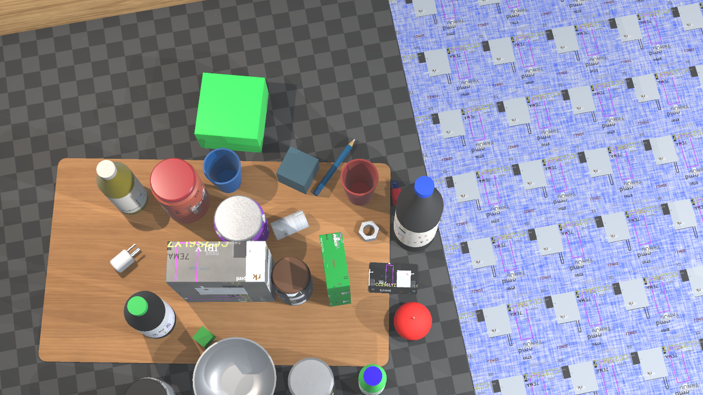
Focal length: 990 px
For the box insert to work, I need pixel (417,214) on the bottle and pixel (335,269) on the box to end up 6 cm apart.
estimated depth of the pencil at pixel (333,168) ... 179 cm.
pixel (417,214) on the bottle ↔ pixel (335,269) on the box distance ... 16 cm.
